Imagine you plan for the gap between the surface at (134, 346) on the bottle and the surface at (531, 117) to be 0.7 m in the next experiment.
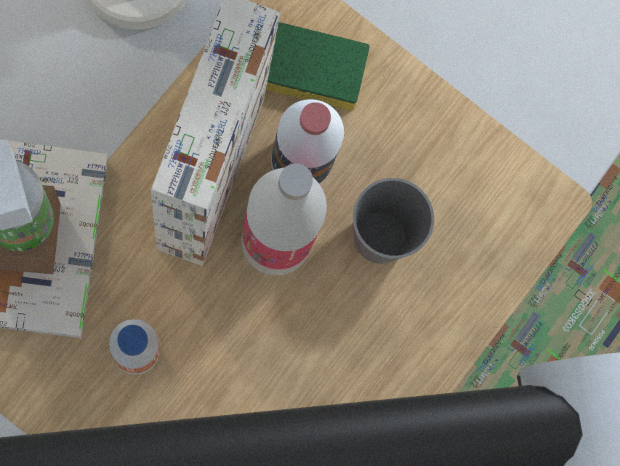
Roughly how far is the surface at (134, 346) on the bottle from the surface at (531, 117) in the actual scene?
0.5 m
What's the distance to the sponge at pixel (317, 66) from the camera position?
1.7 m
